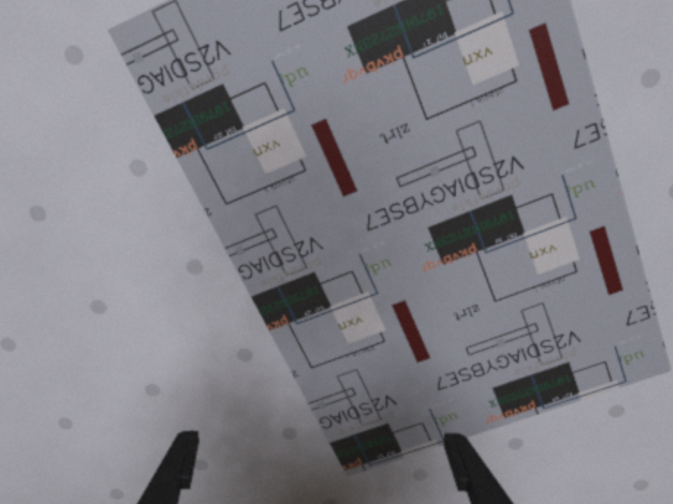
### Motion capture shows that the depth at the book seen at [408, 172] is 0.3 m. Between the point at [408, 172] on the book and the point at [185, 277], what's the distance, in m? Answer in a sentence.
The point at [408, 172] on the book and the point at [185, 277] are 0.119 m apart.

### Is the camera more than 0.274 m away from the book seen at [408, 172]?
Yes.

